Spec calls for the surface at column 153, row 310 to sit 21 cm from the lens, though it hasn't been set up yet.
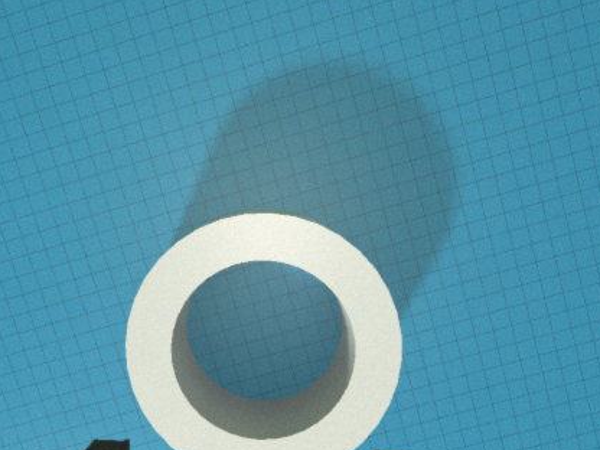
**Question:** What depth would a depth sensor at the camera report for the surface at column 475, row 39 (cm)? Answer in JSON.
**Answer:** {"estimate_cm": 29.2}

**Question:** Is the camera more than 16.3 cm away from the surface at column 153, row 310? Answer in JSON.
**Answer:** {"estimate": true}

